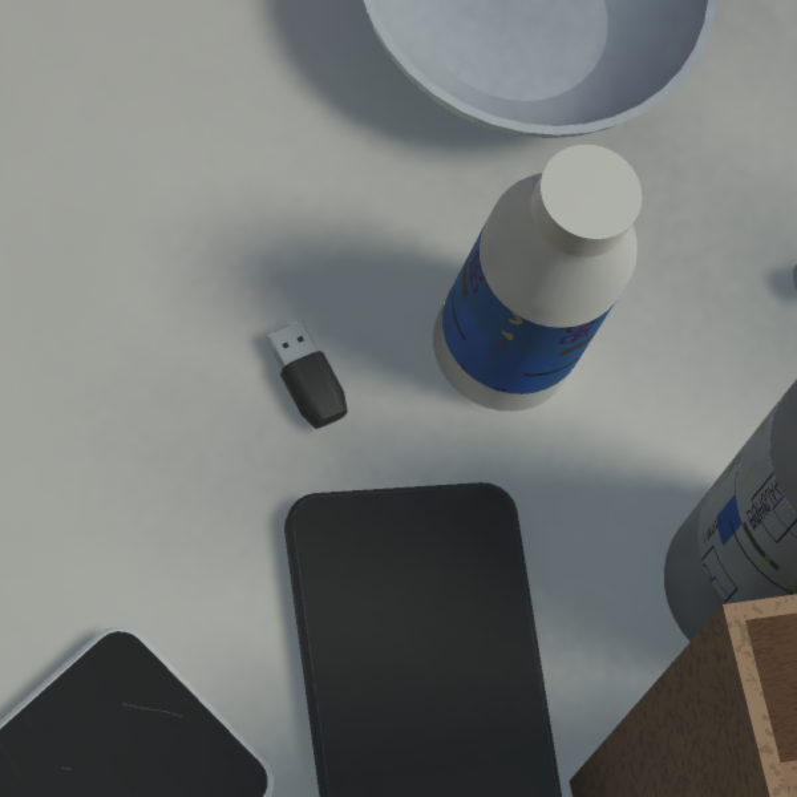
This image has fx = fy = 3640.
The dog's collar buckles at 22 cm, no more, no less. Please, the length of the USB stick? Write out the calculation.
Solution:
Distance ≈ 113.0 cm
Edge pixels: (284, 329), (331, 423)
Span in pixels = √((331 - 284)² + (423 - 329)²) = 105 px
True span = distance · span in pixels / focal length = 113.0 · 105 / 3640 = 3.3 cm
